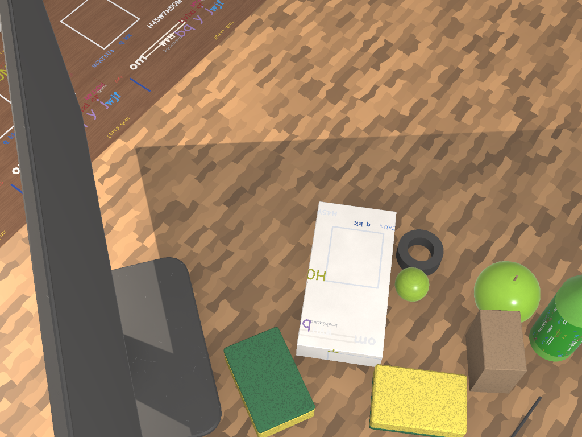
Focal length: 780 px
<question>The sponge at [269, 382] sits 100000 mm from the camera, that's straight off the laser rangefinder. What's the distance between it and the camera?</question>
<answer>Roughly 839 mm. The 100000 mm figure must have the wrong number or unit.</answer>
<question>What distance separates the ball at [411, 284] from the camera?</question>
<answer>894 mm.</answer>
